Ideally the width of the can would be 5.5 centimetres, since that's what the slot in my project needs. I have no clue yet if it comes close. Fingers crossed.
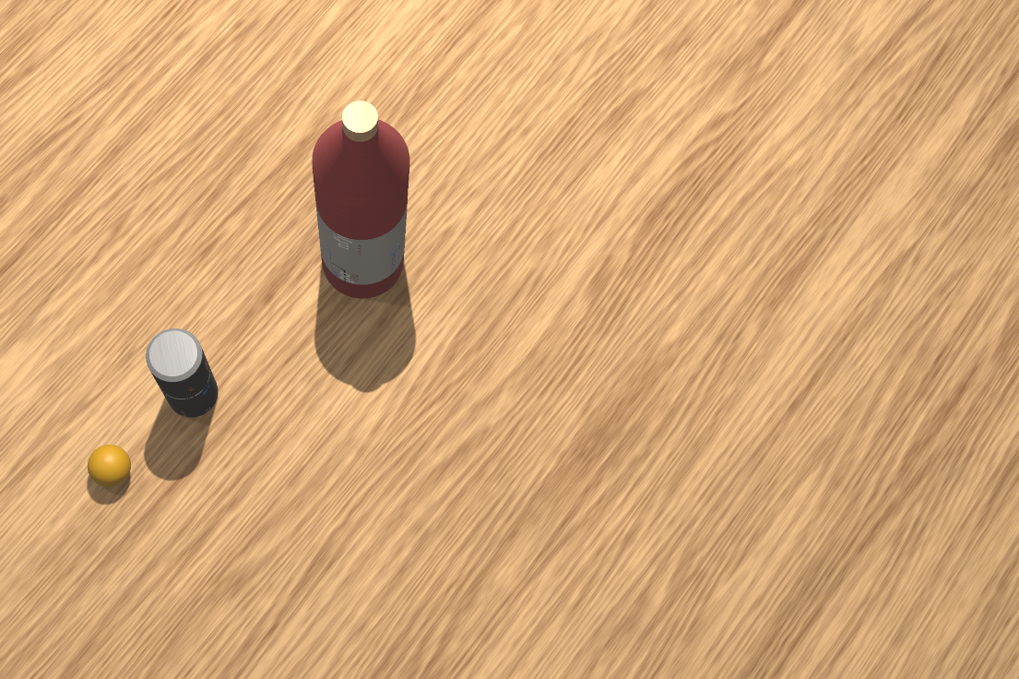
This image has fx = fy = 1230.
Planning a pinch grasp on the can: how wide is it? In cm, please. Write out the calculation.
Depth ≈ 115.2 cm
Edge pixels: (159, 384), (206, 360)
Span in the image = √((206 − 159)² + (384 − 360)²) = 53 px
Actual span = depth × span in the image / focal length = 115.2 × 53 / 1230 = 5.0 cm
